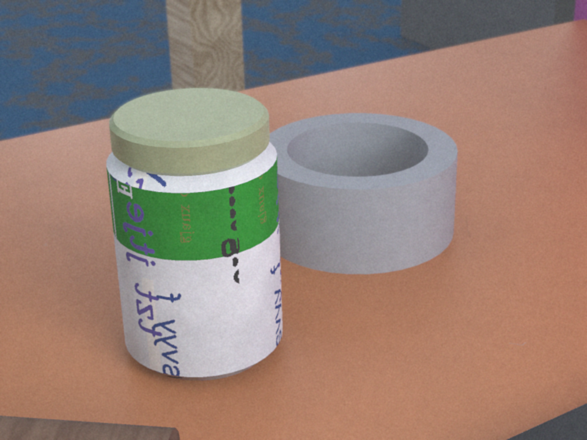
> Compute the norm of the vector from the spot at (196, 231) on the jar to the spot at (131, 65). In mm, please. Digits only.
2595
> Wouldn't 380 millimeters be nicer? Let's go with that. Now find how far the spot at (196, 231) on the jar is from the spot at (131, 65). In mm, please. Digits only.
2595
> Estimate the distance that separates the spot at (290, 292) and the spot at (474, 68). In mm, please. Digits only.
372
